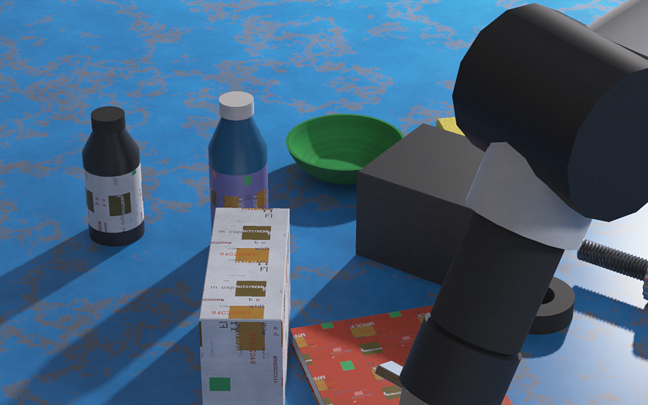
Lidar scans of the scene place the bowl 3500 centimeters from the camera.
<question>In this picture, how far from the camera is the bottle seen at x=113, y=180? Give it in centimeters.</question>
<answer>131 centimeters</answer>
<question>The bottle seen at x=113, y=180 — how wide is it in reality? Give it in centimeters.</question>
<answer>5 centimeters</answer>
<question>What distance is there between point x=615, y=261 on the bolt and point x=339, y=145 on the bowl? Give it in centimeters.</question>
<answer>34 centimeters</answer>
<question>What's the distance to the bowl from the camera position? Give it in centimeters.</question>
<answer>About 150 centimeters, going by the photo. Is 3500 centimeters a typo?</answer>
